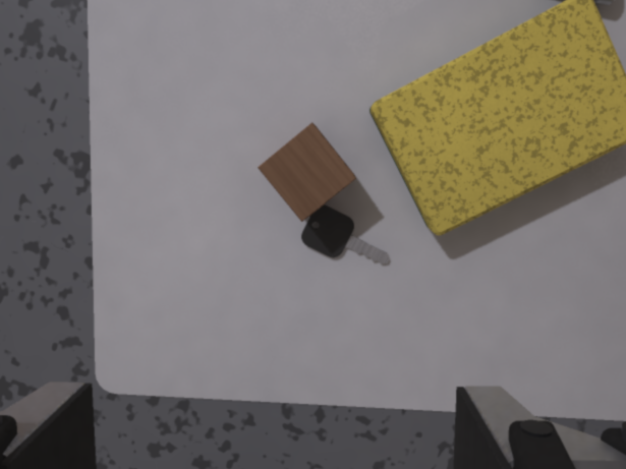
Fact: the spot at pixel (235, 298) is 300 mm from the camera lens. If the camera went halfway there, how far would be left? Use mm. That comes to 150 mm.
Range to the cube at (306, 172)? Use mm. It's 257 mm away.
